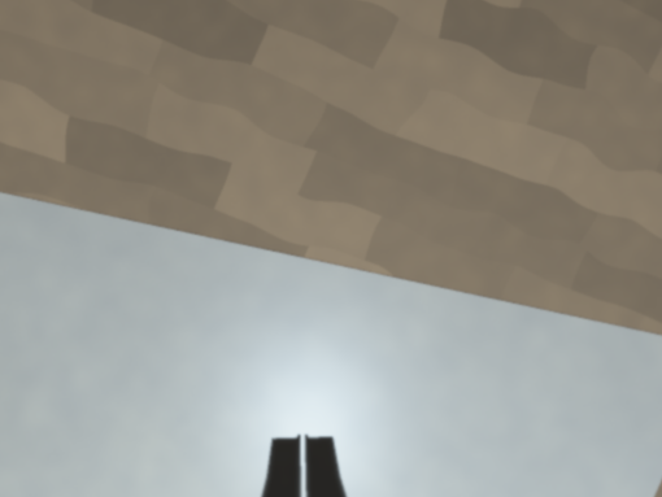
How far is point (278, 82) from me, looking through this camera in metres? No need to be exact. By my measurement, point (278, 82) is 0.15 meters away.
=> 0.15
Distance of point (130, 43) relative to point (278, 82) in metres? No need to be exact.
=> 0.04
